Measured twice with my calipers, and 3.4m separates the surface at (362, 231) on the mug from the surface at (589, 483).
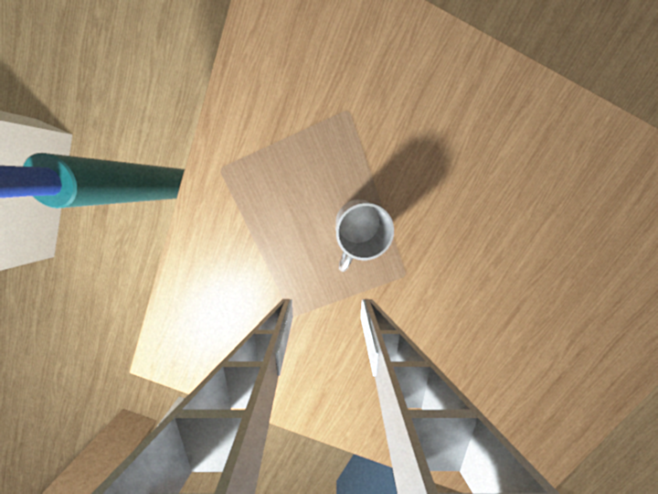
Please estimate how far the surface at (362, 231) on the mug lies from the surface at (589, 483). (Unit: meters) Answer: 3.4
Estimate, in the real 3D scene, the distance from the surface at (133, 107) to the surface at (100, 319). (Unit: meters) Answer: 1.52
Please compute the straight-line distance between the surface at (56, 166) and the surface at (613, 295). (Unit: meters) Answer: 1.4
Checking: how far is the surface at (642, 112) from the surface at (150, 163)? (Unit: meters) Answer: 2.93
